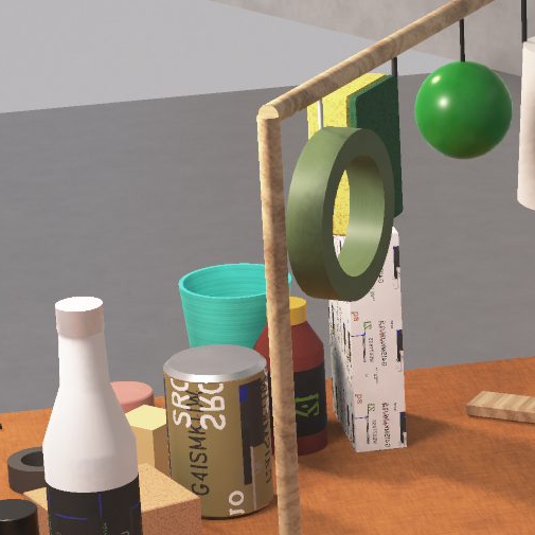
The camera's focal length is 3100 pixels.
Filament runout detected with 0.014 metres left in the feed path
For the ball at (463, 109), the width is 0.07 metres.
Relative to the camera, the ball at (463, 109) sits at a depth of 2.07 metres.
